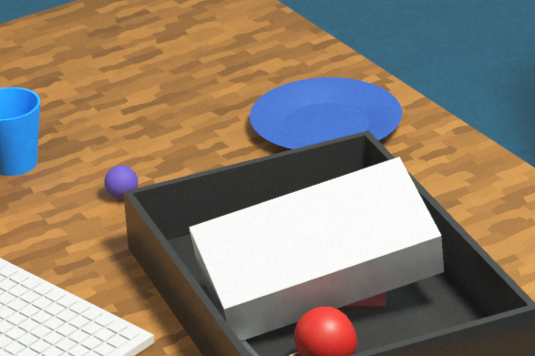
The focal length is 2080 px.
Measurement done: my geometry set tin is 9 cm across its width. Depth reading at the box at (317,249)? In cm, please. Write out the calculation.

Actual size ≈ 13.4 cm
Endpoints: (299, 190), (338, 307)
Apparent size = √((338 − 299)² + (307 − 190)²) = 123 px
Depth = focal length × actual size ÷ apparent size = 2080 × 13.4 ÷ 123 = 226.6 cm
